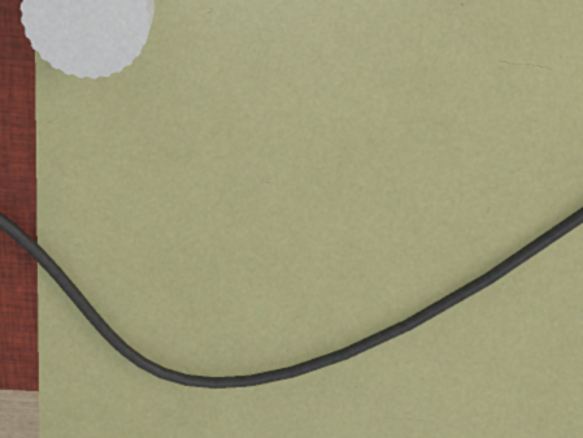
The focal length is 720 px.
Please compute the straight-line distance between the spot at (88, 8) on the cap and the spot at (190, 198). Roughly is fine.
0.11 m

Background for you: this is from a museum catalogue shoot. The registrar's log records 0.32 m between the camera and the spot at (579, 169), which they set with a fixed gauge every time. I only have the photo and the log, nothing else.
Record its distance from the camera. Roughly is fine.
0.32 m

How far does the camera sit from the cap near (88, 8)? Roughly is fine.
0.24 m

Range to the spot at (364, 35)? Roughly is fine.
0.28 m

